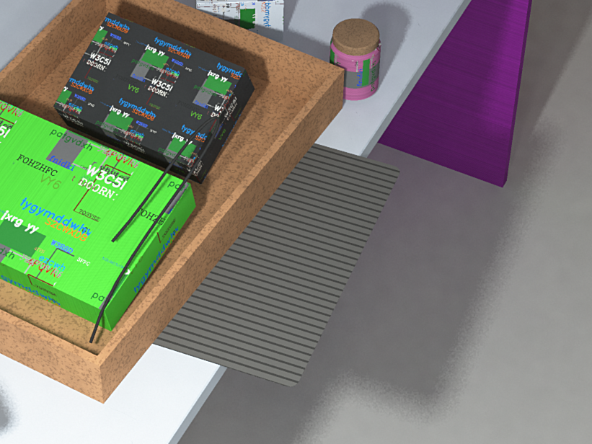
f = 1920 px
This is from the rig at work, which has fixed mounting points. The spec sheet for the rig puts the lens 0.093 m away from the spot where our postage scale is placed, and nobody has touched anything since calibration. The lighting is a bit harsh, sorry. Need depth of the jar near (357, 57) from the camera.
I'd say 2.63 m.
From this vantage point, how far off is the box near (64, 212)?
It's 2.44 m away.
